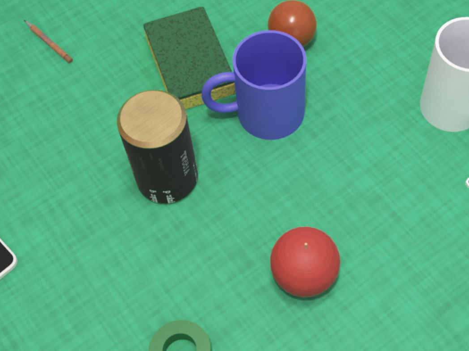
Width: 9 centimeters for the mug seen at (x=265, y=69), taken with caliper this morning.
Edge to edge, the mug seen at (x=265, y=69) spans 9 centimeters.
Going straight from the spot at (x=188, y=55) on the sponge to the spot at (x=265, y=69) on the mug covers 9 centimeters.
